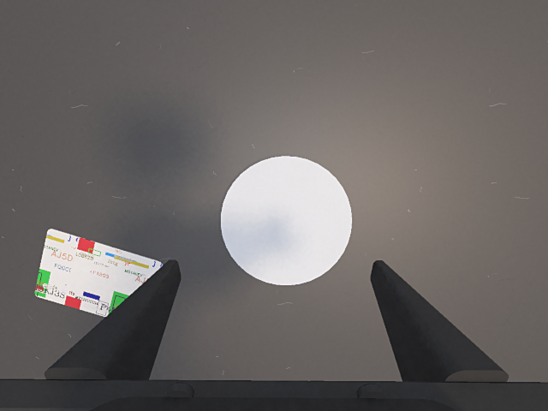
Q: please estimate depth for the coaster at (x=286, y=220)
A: 8 inches.
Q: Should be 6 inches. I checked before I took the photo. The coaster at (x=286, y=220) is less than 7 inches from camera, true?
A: Yep.
